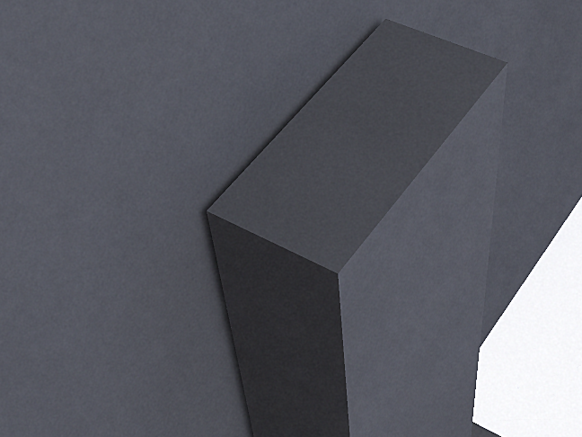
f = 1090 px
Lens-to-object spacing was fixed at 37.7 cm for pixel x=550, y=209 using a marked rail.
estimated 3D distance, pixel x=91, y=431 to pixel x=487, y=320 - 21.5 cm
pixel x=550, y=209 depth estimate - 37.7 cm
